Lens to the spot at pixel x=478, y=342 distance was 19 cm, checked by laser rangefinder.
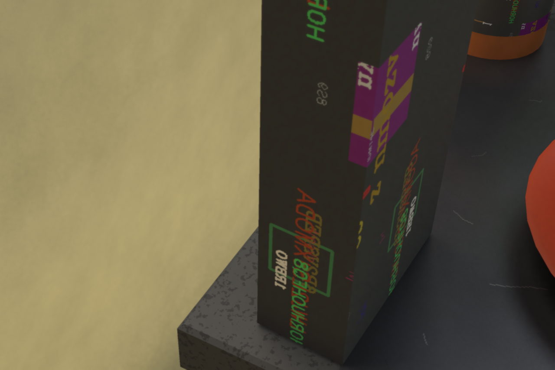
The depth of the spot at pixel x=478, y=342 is 19 cm.
